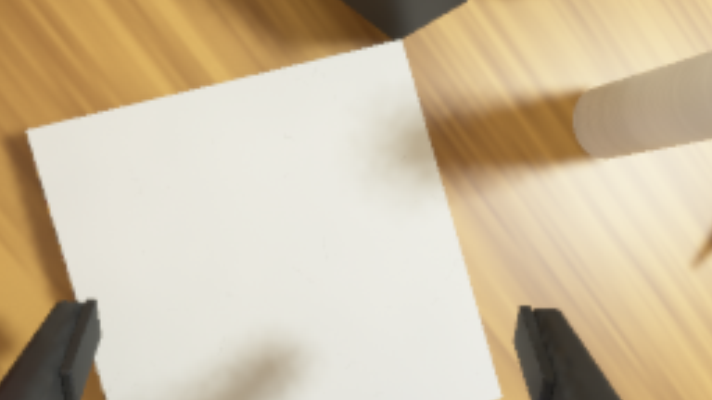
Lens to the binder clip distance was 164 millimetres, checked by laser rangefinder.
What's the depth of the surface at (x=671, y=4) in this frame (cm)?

~26.7 cm.

